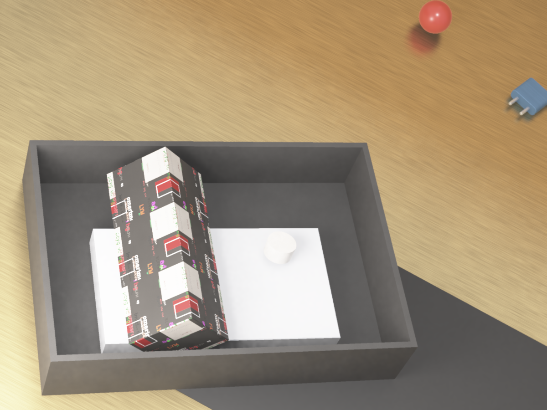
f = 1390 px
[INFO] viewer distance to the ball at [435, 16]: 6 ft
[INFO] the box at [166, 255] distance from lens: 5 ft
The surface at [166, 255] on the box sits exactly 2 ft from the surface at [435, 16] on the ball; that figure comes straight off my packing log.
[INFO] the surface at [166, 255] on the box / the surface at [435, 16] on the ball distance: 2 ft
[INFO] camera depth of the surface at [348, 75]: 6 ft
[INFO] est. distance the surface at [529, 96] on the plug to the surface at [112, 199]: 2 ft
